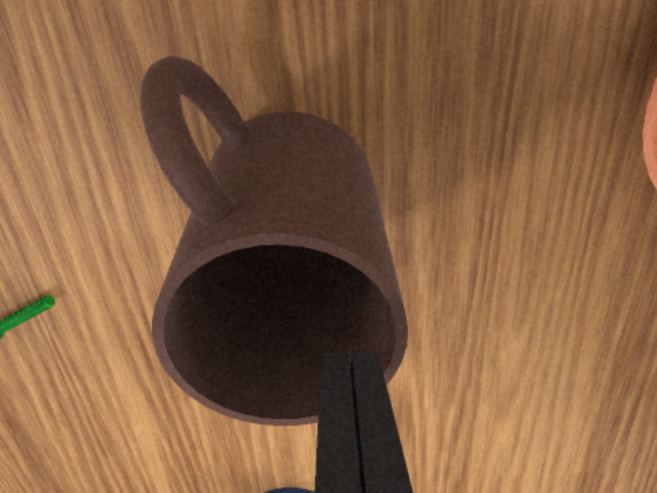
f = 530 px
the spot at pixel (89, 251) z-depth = 0.222 meters
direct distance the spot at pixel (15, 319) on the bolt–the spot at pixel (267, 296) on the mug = 0.121 meters
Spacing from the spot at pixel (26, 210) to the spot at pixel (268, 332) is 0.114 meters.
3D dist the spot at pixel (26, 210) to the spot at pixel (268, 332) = 0.114 meters
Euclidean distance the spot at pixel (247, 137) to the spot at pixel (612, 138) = 0.137 meters
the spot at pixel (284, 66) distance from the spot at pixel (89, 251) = 0.115 meters
